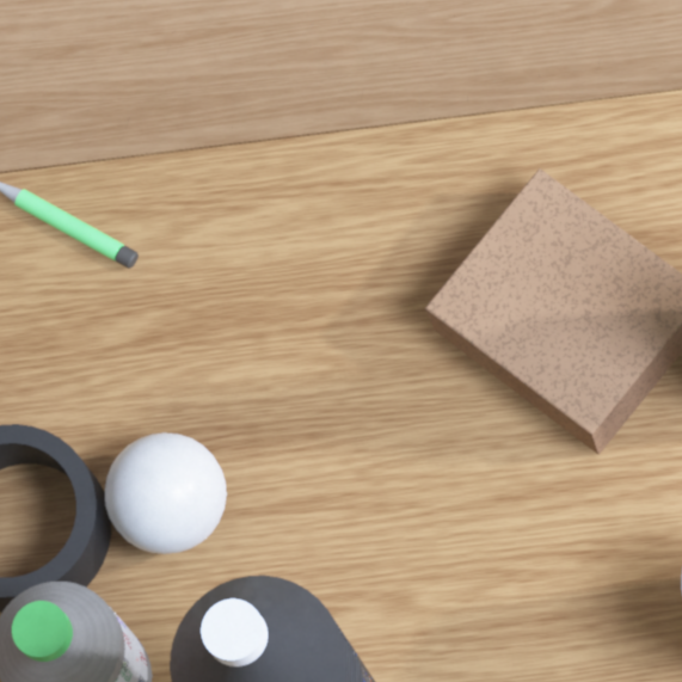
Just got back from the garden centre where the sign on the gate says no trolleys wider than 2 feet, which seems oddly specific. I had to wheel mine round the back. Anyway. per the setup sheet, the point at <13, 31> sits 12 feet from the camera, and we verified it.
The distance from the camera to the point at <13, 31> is 12 feet.
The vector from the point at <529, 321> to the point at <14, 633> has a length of 1 foot.
